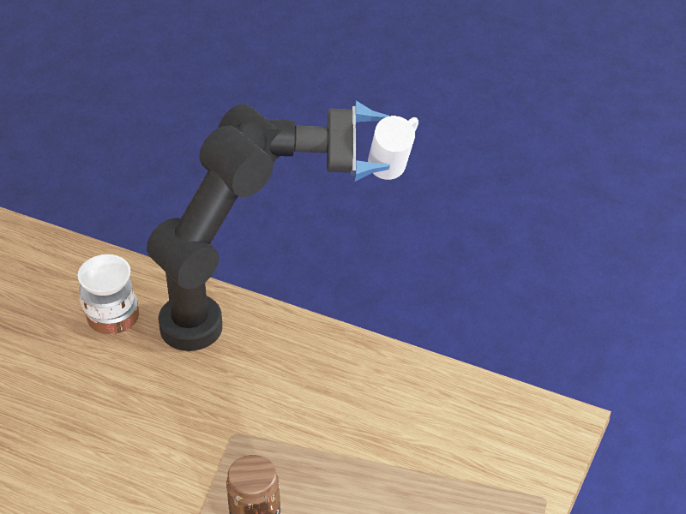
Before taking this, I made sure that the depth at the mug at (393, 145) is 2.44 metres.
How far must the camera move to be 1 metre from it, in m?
1.44 metres
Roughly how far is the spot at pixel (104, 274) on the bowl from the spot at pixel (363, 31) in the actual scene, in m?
~2.12 metres
